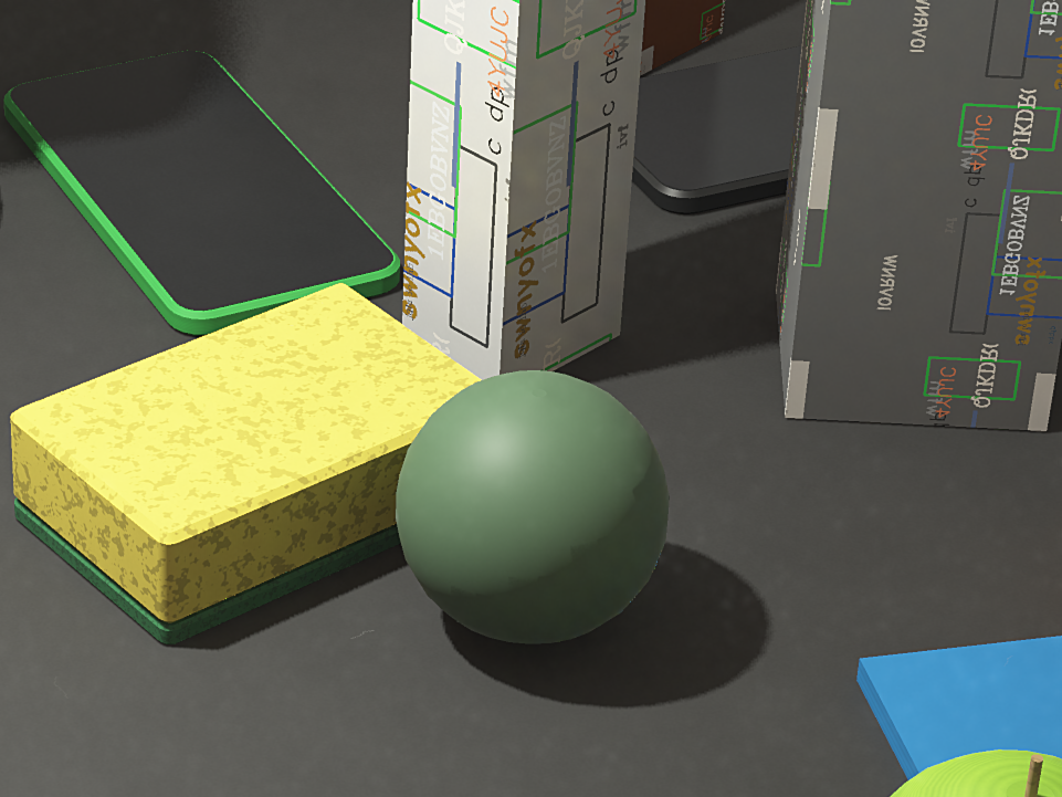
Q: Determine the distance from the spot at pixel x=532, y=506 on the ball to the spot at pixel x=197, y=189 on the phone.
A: Close to 24.2 centimetres.
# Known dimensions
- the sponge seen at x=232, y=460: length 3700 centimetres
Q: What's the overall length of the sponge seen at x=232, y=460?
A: It looks closer to 11.8 centimetres, so I'd double-check that 3700 centimetres.
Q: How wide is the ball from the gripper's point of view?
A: I'd say 6.5 centimetres.
